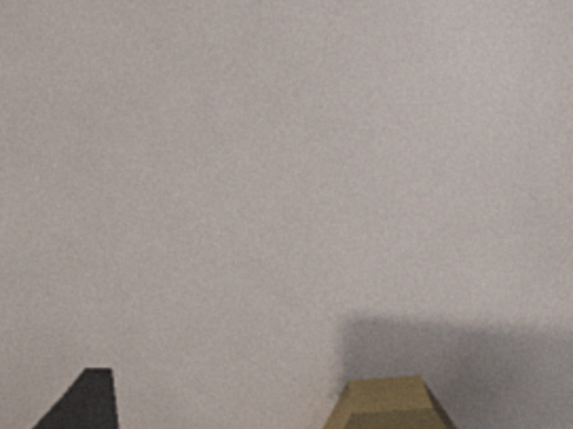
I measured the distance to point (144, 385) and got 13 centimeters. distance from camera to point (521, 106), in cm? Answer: The distance from the camera to point (521, 106) is 11.5 centimeters.
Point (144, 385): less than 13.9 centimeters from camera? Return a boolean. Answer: true
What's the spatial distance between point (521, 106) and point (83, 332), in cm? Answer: Going straight from point (521, 106) to point (83, 332) covers 10.6 centimeters.
